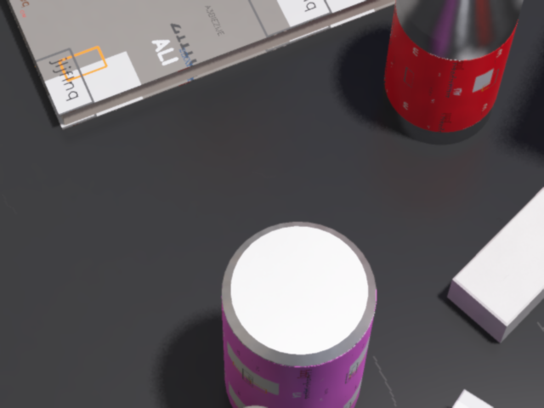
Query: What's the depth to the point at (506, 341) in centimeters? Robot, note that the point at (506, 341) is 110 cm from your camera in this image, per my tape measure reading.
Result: 110
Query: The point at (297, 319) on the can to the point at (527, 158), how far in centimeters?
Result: 28.4
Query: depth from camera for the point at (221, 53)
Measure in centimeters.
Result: 115.9
